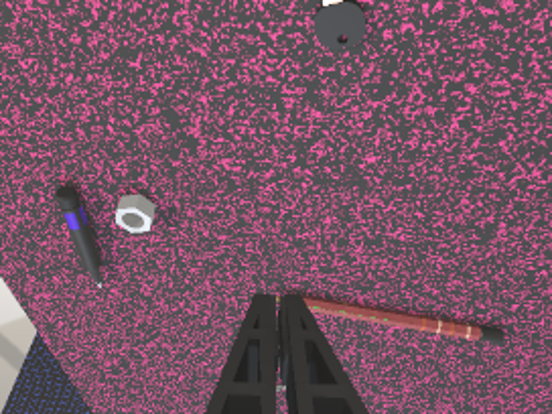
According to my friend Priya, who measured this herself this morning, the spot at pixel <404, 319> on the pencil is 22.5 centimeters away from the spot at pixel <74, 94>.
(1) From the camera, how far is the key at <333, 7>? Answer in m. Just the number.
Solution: 0.206
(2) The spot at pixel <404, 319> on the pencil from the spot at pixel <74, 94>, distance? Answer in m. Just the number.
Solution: 0.225
